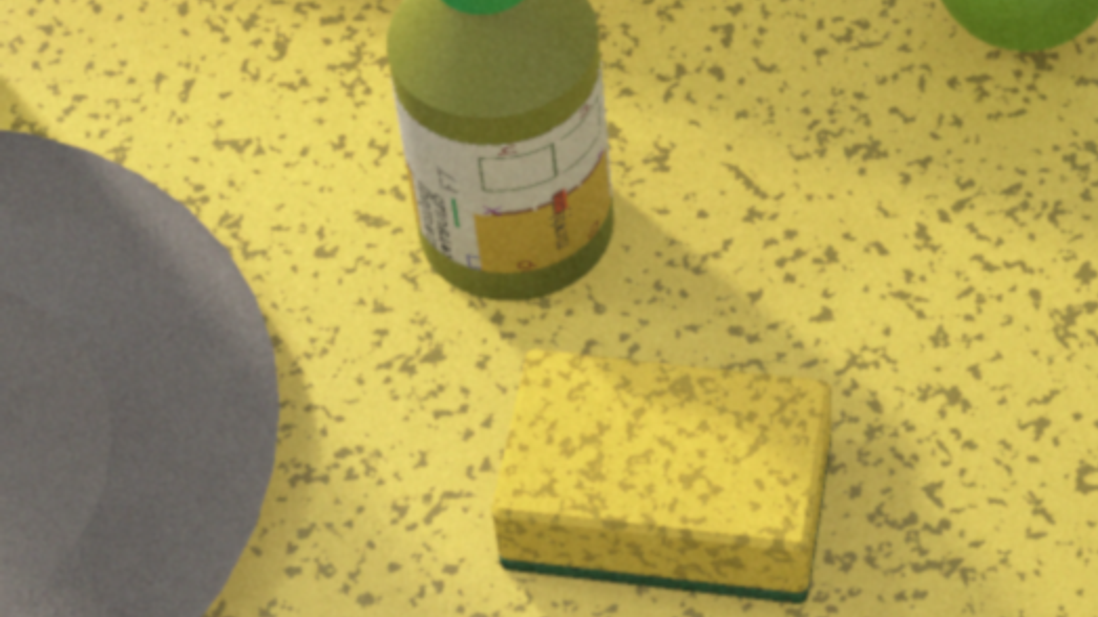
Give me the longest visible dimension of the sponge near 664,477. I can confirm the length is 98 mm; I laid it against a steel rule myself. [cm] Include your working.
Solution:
Real size ≈ 9.8 cm, as given
So the length is 9.8 cm.
